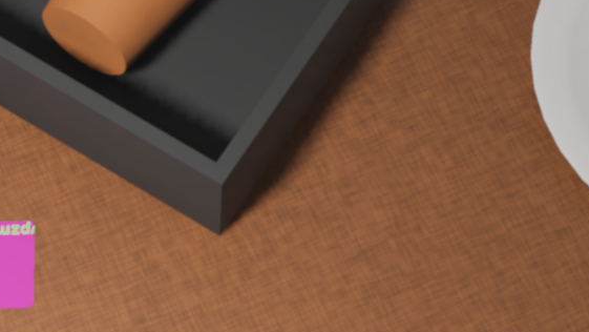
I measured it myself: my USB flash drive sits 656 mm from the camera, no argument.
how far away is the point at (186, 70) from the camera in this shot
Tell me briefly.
Depth: 1098 mm.
